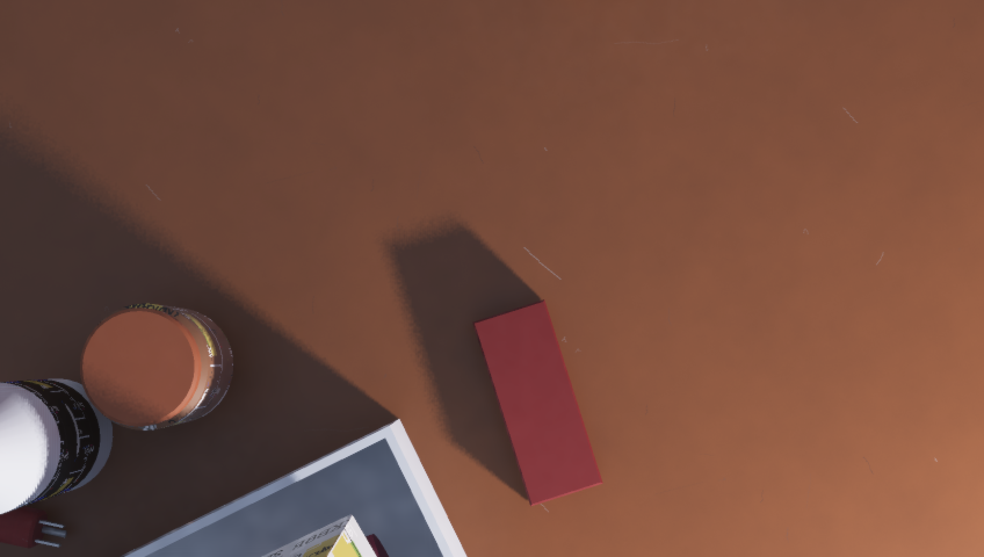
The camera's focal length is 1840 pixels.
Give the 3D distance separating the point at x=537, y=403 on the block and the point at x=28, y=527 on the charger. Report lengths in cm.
About 33.9 centimeters, straight-line.
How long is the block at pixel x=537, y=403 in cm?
12.5 centimeters.
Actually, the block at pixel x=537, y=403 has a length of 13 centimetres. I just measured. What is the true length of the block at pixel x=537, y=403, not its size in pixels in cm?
I'll go with the given 13 centimeters.
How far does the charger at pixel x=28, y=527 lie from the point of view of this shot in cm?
The depth is 123.7 centimeters.
